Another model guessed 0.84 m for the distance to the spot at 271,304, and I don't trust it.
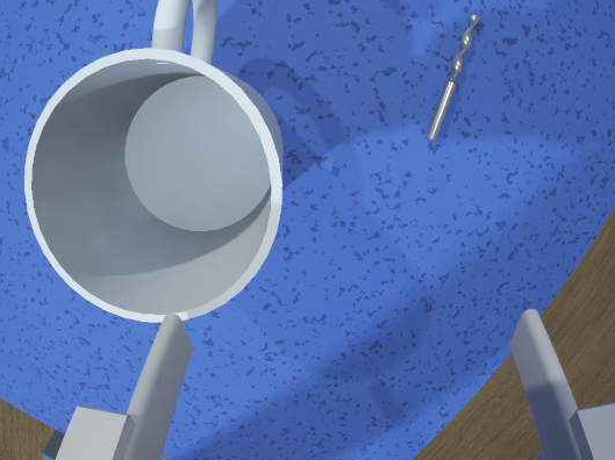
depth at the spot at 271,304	0.216 m
